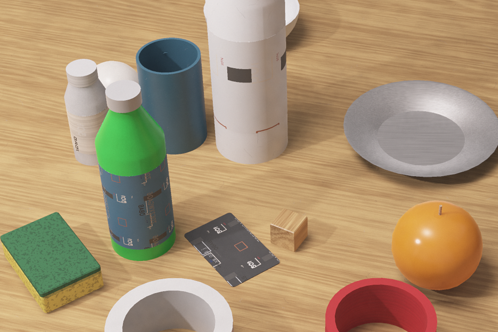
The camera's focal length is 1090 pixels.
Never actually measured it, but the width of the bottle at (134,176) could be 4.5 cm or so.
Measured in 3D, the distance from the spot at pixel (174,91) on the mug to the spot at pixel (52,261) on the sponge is 21.5 cm.
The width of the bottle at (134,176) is 5.9 cm.
